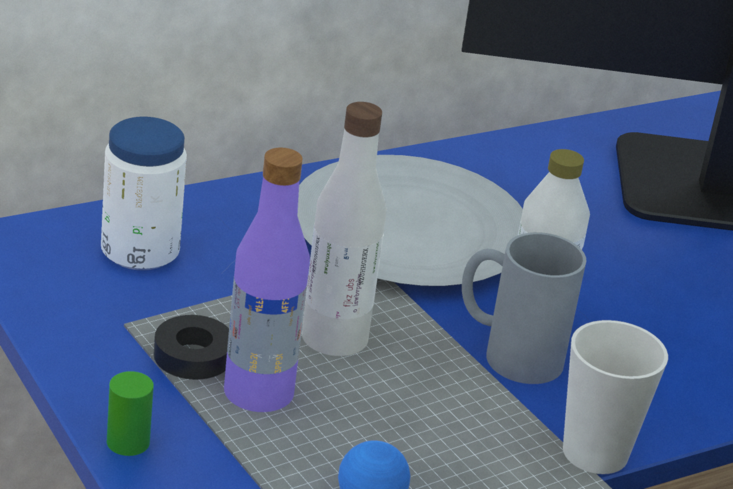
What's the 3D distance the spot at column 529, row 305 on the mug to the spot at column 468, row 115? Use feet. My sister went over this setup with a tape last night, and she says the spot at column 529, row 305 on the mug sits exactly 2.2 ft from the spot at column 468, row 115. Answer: 2.2 ft
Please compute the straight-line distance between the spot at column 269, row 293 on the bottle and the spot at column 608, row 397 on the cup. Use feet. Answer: 0.9 ft
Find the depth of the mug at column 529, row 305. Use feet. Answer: 4.9 ft
